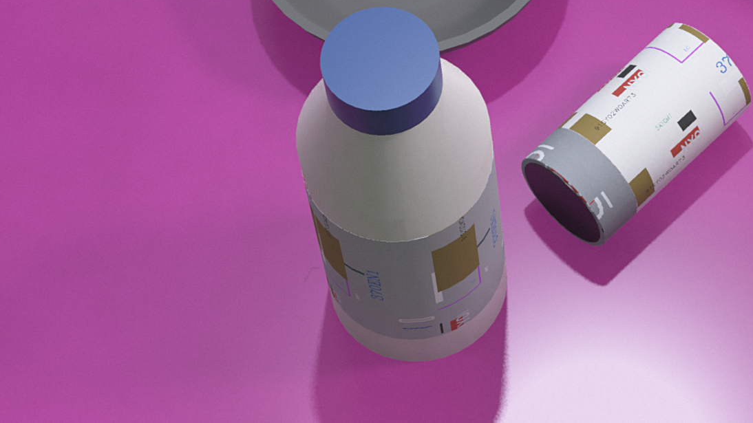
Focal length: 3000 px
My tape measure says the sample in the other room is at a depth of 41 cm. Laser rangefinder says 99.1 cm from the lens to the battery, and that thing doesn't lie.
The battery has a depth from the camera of 99.1 cm.
